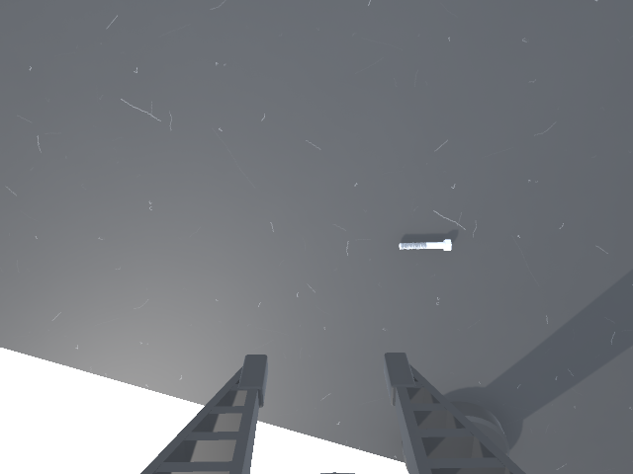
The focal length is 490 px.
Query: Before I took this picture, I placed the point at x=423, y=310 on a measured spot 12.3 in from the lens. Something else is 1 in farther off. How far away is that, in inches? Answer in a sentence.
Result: Going by the figure you gave, it's 13.3 in.
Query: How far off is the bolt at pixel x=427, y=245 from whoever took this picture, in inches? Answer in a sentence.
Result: The distance between the lens and the bolt at pixel x=427, y=245 is 11.4 in.
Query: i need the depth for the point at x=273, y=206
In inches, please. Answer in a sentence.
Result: The point at x=273, y=206 has a depth from the camera of 11.3 in.
